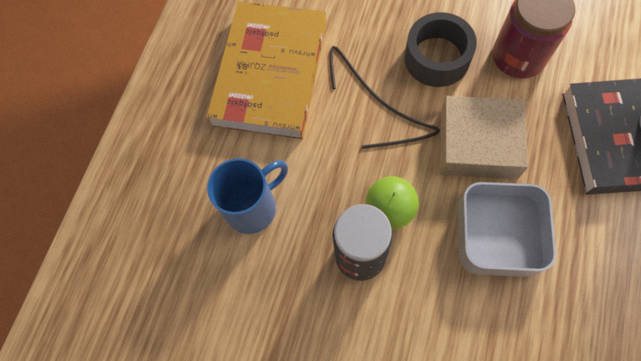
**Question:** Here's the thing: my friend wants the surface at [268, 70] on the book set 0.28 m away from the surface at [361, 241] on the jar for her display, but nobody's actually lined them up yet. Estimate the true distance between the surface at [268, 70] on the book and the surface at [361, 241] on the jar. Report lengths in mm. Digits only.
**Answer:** 339

